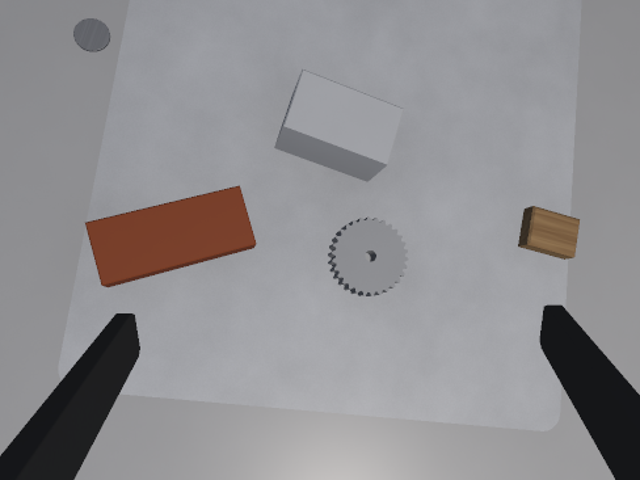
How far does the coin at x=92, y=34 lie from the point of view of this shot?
The depth is 32.5 centimeters.
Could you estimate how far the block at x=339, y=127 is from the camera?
Estimated at 30.3 centimeters.
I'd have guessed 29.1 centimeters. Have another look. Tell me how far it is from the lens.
Its depth is about 30.3 centimeters.
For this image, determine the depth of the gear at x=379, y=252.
About 32.8 centimeters.
